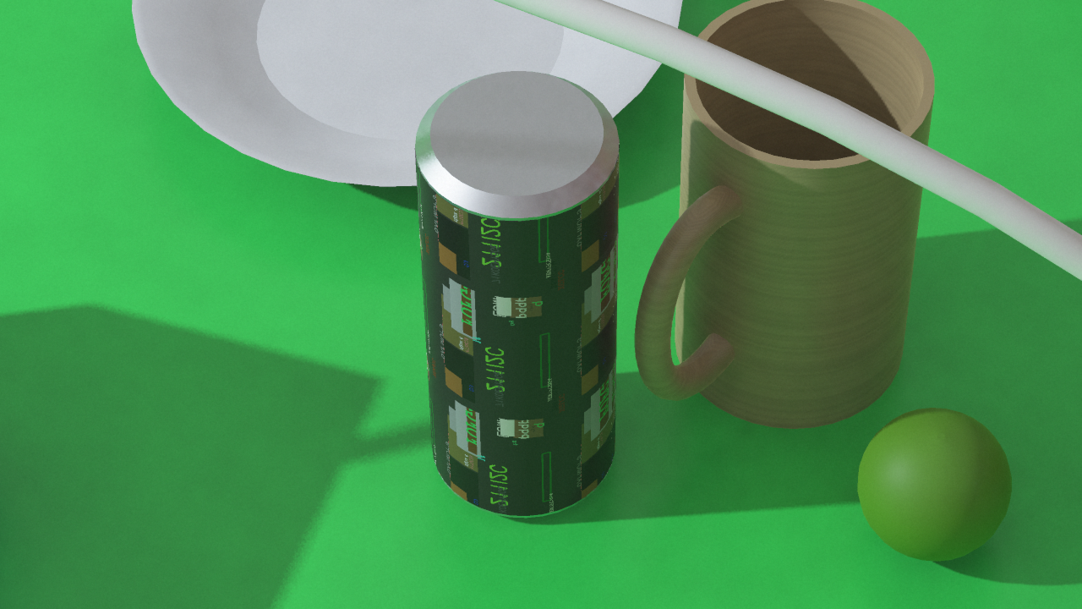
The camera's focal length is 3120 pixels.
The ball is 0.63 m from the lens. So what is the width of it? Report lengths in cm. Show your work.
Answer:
Depth: about 63.0 cm (as stated)
Edges: (858, 480), (1011, 489)
Size in pixels = sqrt((1011 - 858)^2 + (489 - 480)^2) = 153 px
Physical size = depth * size in pixels / focal length = 63.0 * 153 / 3120 = 3.1 cm
